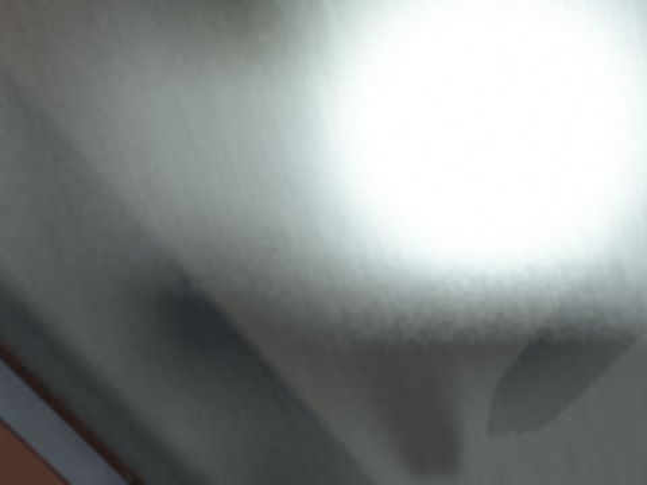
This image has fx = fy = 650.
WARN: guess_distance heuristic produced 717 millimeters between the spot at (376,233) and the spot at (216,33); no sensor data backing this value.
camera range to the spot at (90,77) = 94 millimeters
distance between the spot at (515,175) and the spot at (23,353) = 83 millimeters
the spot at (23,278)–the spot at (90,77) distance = 33 millimeters
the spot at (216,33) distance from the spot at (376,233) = 38 millimeters
